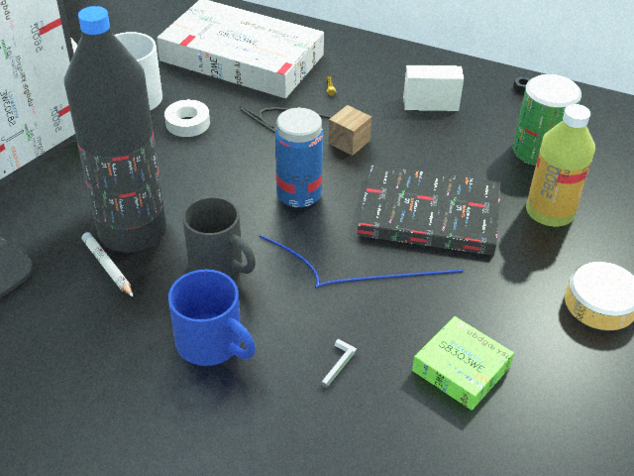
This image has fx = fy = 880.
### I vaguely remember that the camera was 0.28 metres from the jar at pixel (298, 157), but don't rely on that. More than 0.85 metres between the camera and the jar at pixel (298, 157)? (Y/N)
Y.

